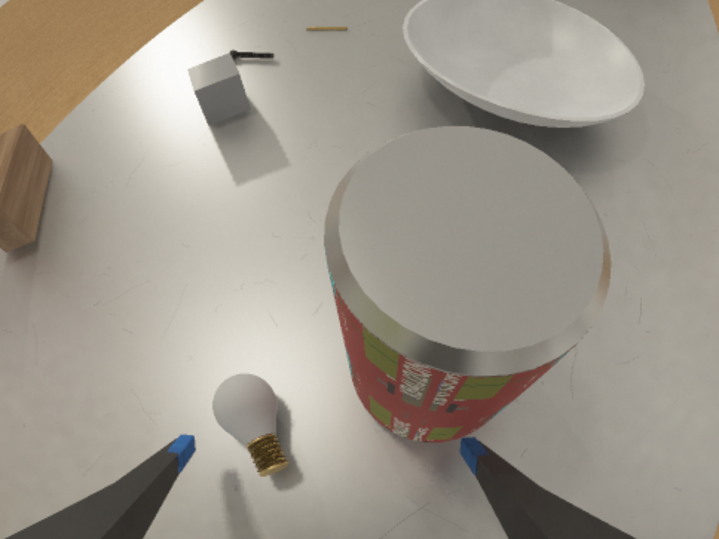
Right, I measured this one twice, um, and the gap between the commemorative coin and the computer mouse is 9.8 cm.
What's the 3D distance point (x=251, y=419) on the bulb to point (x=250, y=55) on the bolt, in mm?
284 mm
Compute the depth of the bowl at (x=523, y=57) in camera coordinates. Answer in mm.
310 mm
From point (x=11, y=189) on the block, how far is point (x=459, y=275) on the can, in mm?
288 mm
